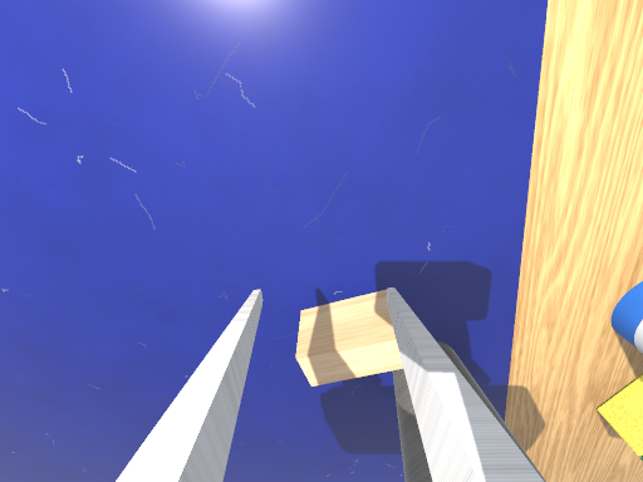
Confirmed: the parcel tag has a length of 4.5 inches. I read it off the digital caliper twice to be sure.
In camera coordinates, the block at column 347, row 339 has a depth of 5.6 inches.
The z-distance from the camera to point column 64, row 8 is 4.2 inches.
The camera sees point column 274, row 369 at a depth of 8 inches.
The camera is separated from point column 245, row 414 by 9.1 inches.
